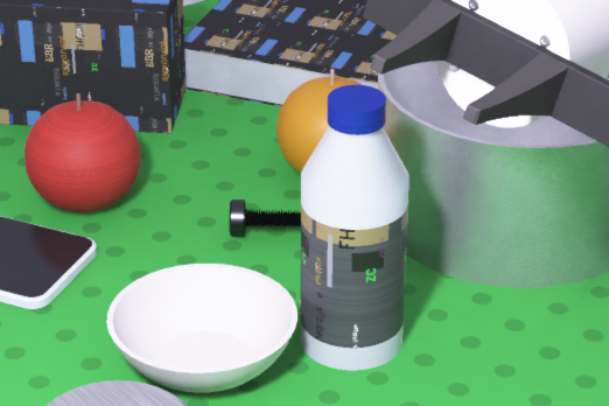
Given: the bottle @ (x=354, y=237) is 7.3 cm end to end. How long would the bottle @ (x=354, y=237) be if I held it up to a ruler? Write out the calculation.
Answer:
Actual span = 7.3 cm (as stated)
There's nothing to calculate: the length is 7.3 cm.
